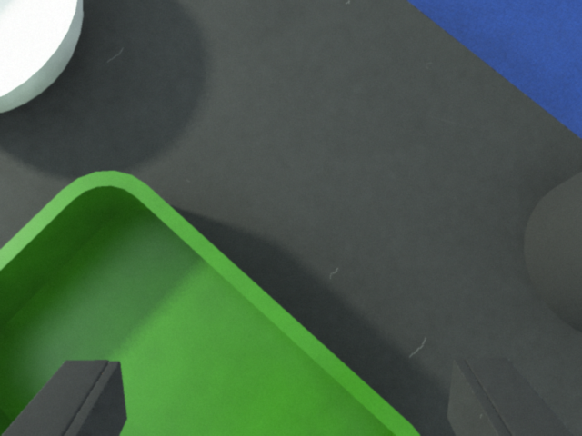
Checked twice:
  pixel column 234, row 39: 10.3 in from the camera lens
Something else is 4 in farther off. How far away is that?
14.3 in
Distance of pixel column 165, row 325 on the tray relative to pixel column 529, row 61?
52.5 in
